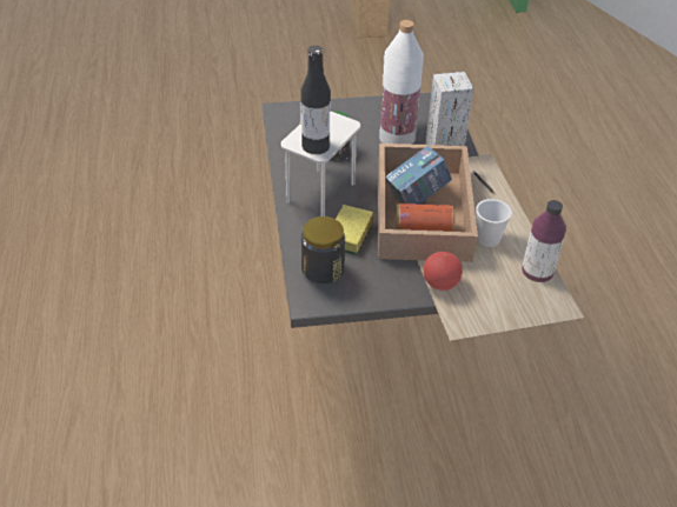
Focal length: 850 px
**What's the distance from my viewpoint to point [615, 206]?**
3.34 metres

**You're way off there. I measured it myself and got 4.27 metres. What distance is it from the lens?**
4.27 metres

